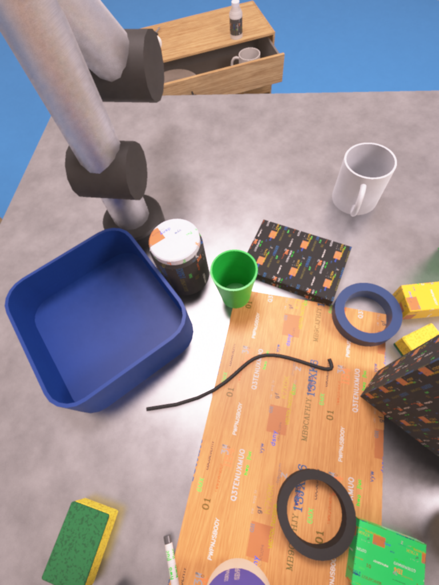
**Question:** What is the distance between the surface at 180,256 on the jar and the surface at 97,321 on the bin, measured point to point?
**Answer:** 9 inches

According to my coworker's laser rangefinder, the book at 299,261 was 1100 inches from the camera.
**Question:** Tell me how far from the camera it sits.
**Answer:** That 1100 inches doesn't fit this picture. I'd estimate 23 inches.

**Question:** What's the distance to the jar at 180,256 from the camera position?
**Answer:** 20 inches

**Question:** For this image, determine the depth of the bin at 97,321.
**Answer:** 23 inches

